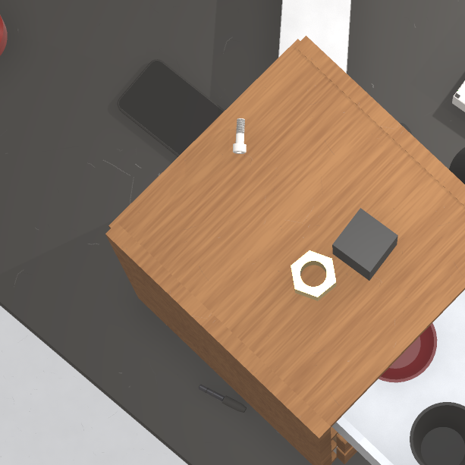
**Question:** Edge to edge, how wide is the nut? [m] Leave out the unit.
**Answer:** 0.04

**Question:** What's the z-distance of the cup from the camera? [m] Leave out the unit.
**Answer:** 2.09

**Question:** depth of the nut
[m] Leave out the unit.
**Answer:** 1.99

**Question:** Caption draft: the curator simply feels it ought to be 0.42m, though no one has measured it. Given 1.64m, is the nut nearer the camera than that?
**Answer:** no

